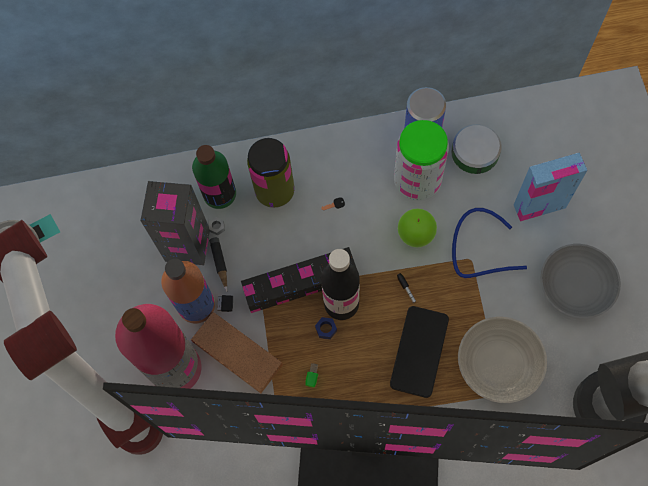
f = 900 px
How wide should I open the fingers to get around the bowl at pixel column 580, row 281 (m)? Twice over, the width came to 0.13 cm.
I think there's been a mix-up: it looks like 0.13m, not 0.13 cm.
